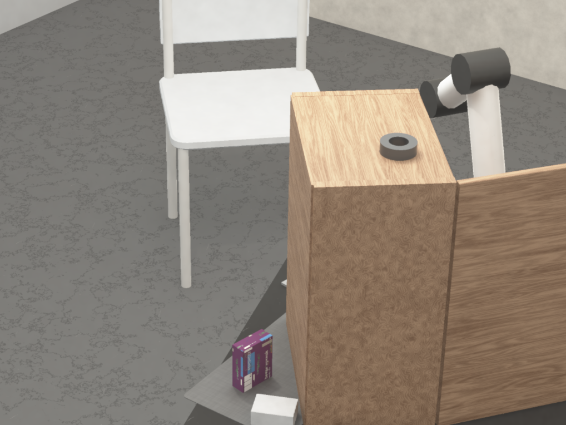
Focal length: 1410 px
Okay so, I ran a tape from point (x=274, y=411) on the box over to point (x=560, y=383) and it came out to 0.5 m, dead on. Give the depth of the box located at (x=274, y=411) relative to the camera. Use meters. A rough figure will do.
2.4 m

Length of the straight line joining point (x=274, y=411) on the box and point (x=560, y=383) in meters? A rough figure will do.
0.5 m

